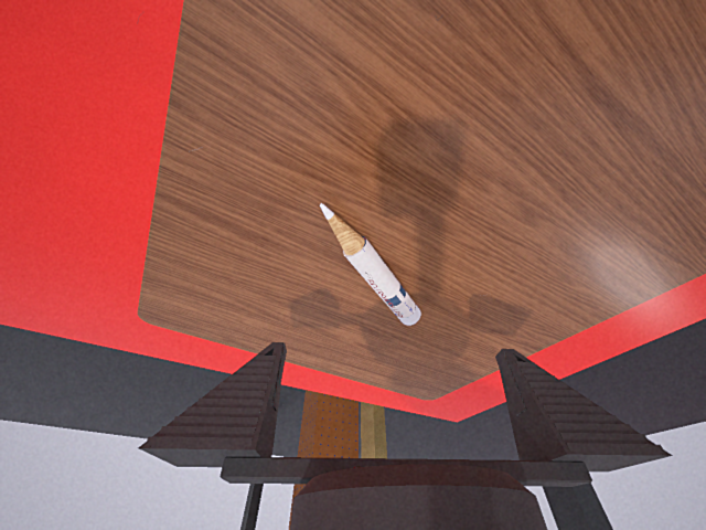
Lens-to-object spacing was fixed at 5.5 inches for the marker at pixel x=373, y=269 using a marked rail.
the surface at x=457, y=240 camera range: 5.6 inches
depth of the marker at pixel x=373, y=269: 5.5 inches
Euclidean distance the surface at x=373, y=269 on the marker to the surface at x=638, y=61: 4.6 inches
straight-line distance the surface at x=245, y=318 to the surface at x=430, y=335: 5.1 inches
